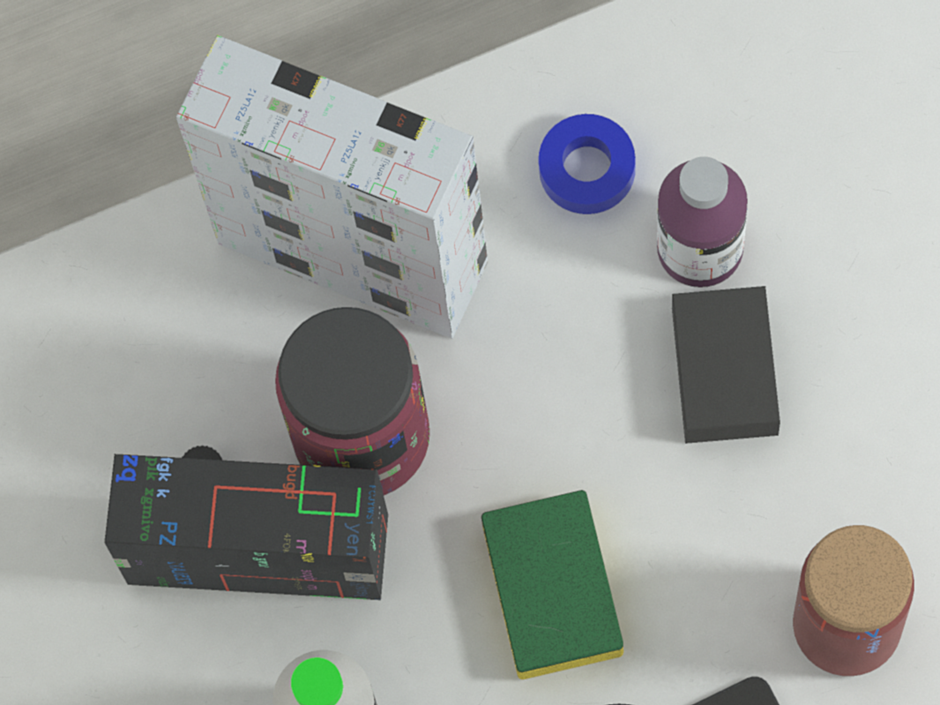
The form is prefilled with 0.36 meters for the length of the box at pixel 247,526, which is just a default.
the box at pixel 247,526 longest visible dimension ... 0.18 meters
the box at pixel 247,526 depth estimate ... 2.1 meters
